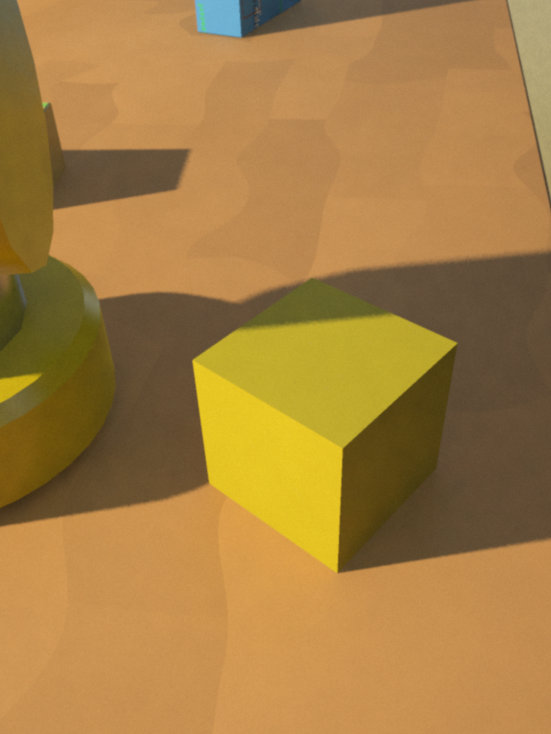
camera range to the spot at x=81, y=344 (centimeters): 21.3
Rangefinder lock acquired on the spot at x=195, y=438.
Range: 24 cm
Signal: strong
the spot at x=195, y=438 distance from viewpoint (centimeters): 24
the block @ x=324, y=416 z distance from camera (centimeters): 17.6
